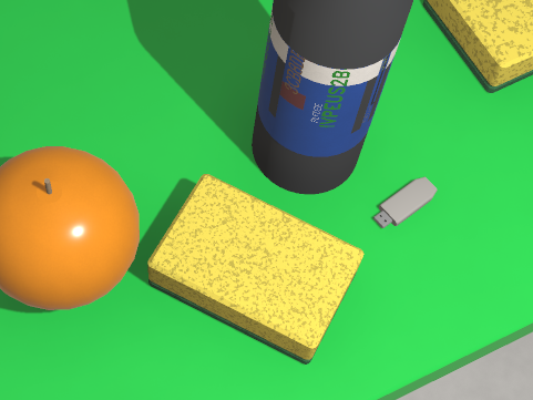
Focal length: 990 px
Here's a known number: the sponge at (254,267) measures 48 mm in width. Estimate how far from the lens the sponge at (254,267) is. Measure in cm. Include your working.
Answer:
Real span ≈ 4.8 cm (as stated)
Edges: (224, 322), (280, 209)
Span in pixels = √((280 − 224)² + (322 − 209)²) = 126 px
Distance = focal length × real span / span in pixels = 990 × 4.8 / 126 = 37.7 cm
